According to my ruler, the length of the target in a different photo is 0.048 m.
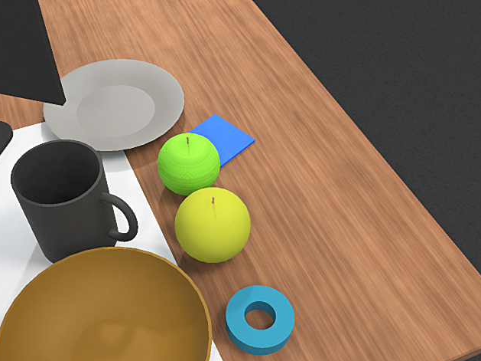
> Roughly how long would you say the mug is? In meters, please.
Approximately 0.122 m.
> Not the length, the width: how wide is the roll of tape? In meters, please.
Approximately 0.068 m.
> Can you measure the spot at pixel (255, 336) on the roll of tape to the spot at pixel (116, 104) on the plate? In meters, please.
Approximately 0.404 m.
